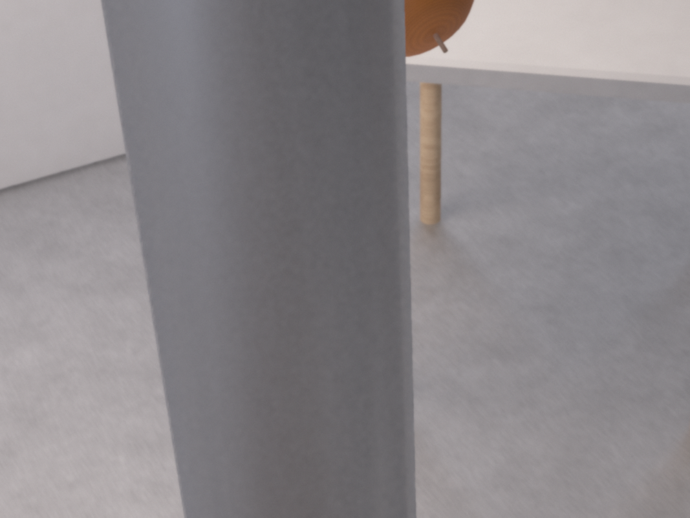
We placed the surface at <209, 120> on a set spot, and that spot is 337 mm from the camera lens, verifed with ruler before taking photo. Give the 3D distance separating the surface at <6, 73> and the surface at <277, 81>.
~1776 mm
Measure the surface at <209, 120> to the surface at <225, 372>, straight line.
~70 mm
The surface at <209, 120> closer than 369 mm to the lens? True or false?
True
